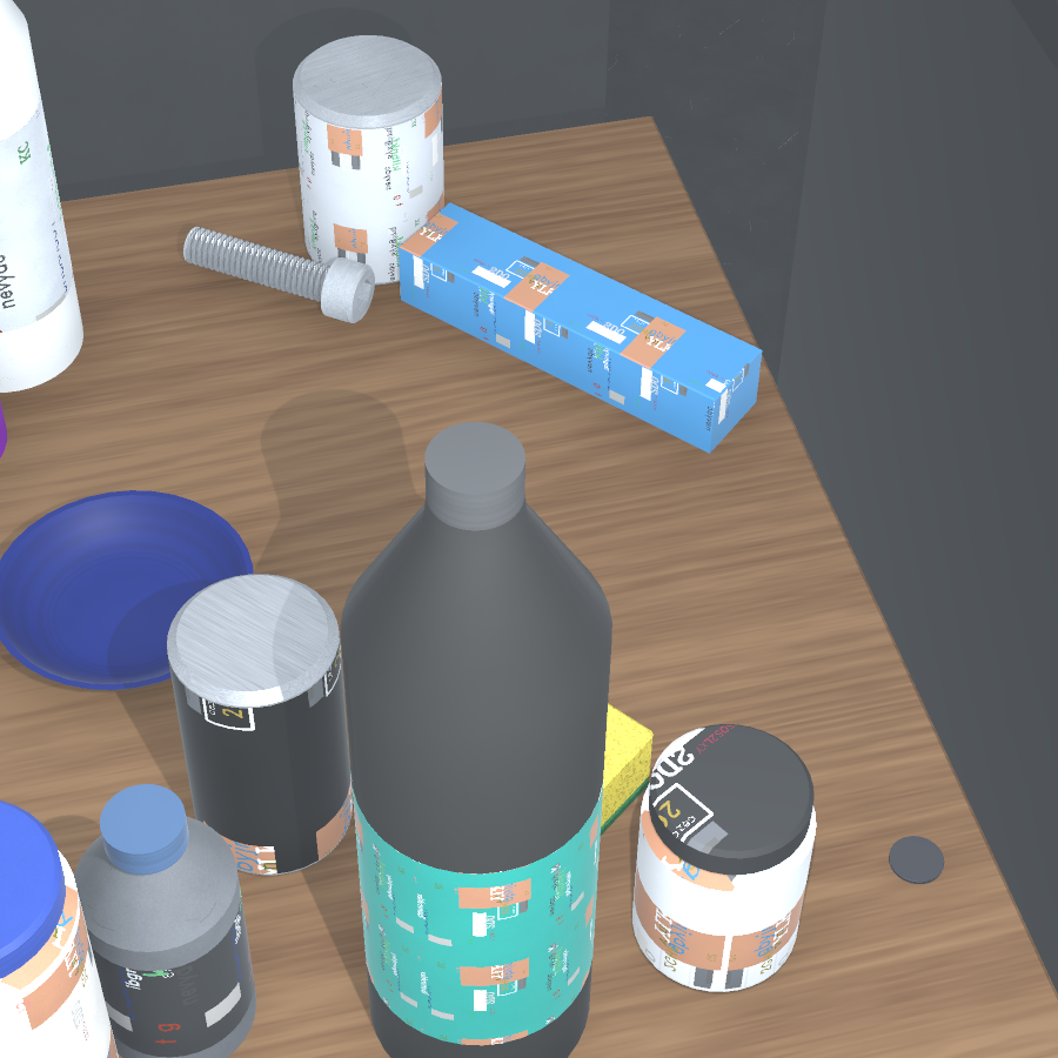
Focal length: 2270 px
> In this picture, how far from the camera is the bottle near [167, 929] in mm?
~811 millimetres
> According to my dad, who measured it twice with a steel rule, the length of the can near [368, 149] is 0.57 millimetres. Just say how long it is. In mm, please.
0.57 millimetres can't be right. It looks like about 118 millimetres.
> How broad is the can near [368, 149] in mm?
~72 millimetres
